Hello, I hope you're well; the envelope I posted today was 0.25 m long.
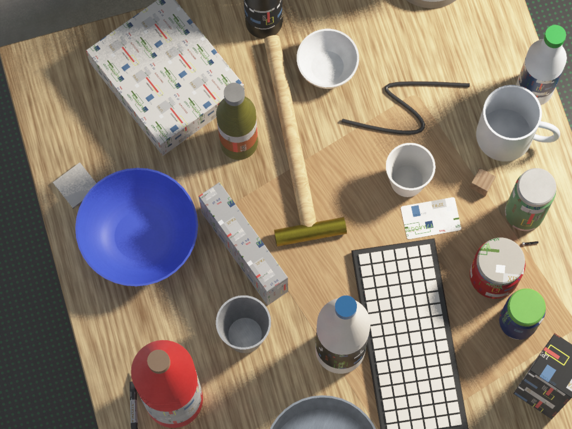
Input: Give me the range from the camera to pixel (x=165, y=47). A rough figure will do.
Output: Depth: 2.7 m.
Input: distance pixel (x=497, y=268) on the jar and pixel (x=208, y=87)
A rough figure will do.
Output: Around 0.5 m.
